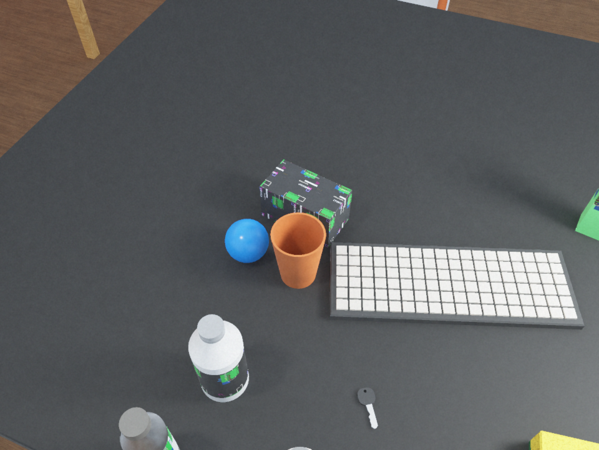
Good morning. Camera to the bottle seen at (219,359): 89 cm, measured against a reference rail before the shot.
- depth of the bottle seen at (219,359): 89 cm
